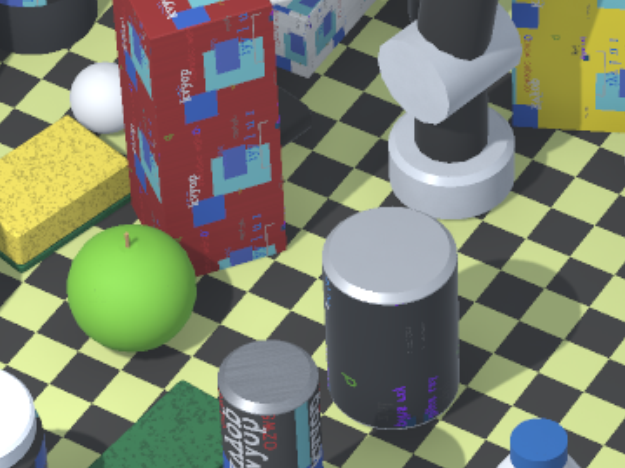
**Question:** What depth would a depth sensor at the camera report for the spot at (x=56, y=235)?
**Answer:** It's roughly 7.9 ft from the lens.

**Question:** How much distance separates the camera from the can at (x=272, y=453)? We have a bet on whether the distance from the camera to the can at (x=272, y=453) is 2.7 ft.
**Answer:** I'd say 7.1 ft.

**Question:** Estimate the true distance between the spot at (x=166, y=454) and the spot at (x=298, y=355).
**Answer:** Just about 0.4 ft.

